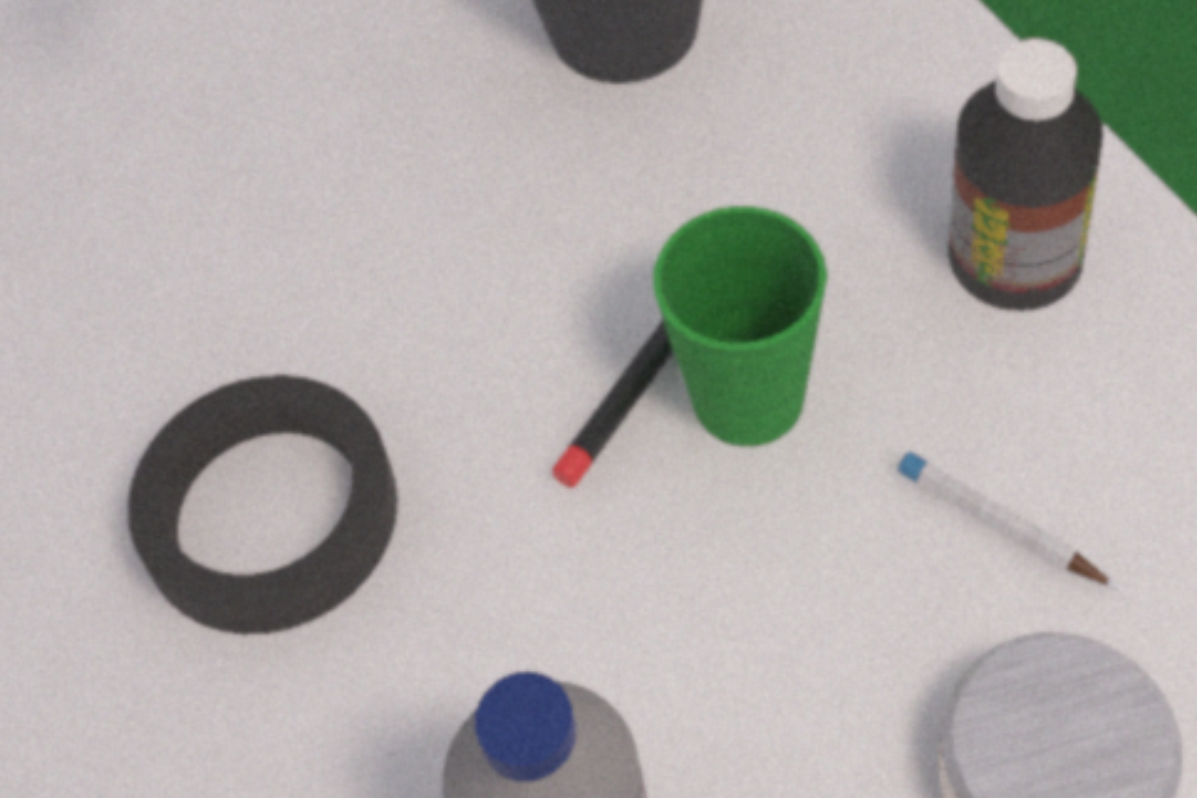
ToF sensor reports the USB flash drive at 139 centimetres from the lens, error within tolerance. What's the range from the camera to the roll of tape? 80 centimetres.
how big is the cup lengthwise I'd say 10 centimetres.
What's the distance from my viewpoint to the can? The can sits about 73 centimetres away.
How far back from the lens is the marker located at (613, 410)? It's roughly 85 centimetres from the lens.
